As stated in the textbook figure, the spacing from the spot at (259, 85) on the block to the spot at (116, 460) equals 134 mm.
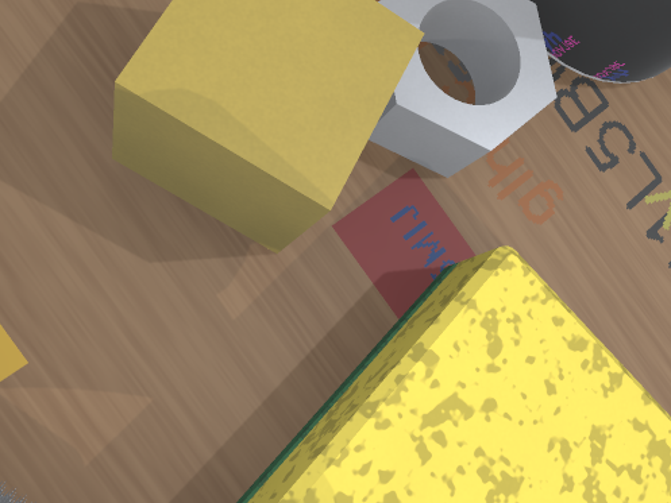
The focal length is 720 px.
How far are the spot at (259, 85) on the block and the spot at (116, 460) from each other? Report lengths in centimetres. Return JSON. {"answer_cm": 13.4}
